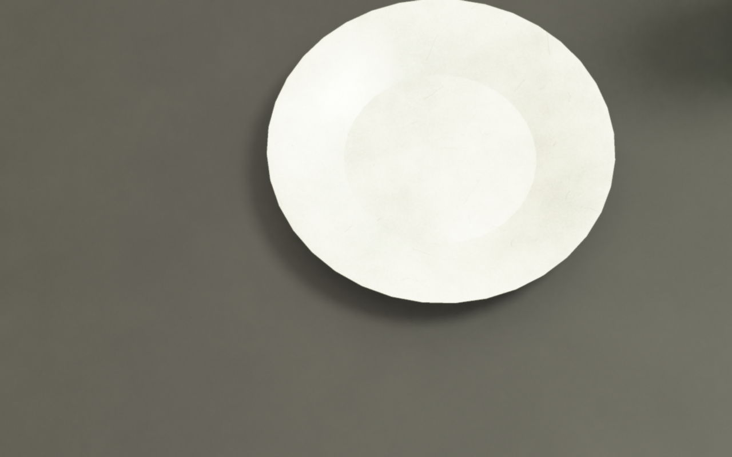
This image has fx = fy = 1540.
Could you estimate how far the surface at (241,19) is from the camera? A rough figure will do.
30 in
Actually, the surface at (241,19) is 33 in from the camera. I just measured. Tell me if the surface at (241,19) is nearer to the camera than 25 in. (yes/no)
No
